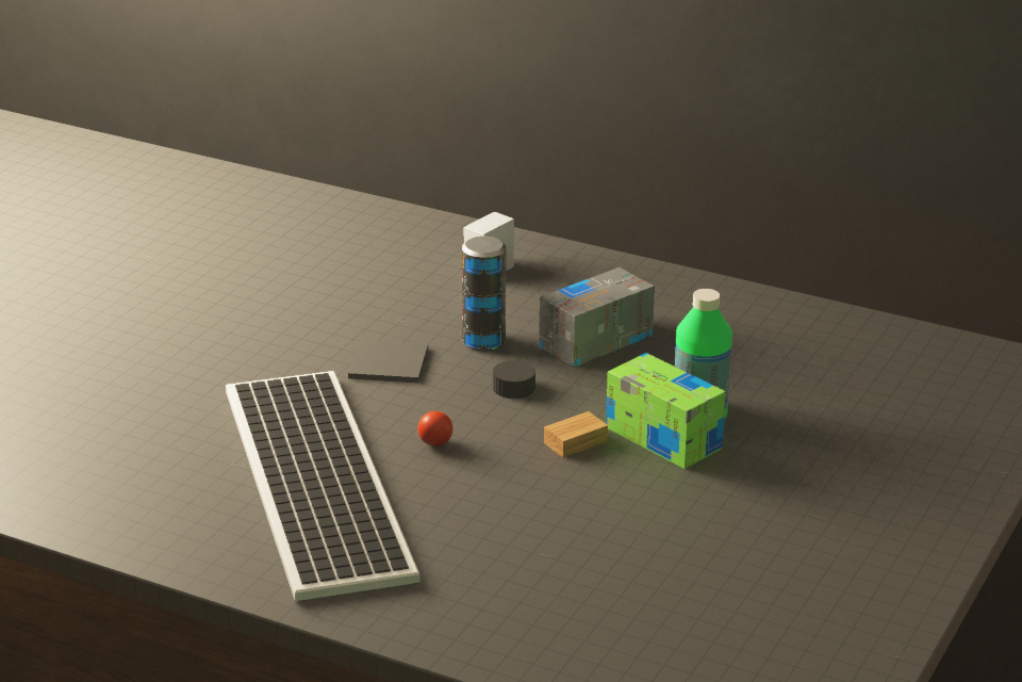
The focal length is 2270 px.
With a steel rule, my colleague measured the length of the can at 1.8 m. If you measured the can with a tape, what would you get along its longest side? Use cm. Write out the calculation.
1.8 m can't be right, so I'll go by the picture.
Depth ≈ 273.7 cm
Endpoints: (483, 237), (483, 351)
Span in pixels = 351 − 237 = 114 px
Actual span = depth × span in pixels ÷ focal length = 273.7 × 114 ÷ 2270 = 13.7 cm
